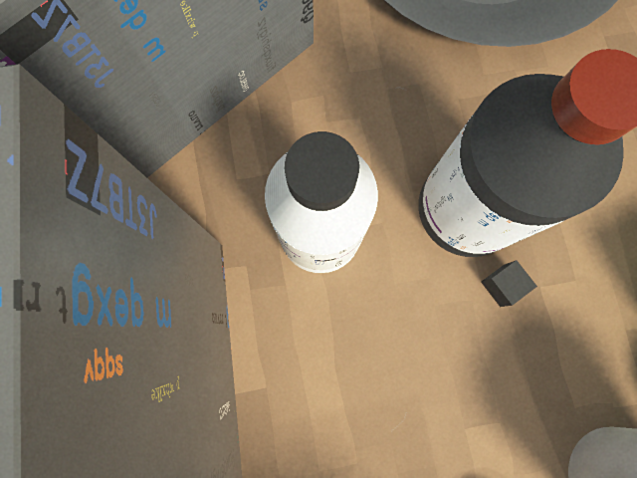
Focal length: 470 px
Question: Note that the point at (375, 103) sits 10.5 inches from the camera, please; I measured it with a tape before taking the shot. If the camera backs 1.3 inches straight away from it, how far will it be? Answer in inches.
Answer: That comes to 11.8 inches.

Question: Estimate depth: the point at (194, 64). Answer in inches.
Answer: Depth: 8.3 inches.

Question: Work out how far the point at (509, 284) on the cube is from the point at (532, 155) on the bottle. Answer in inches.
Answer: I get 3.8 inches.

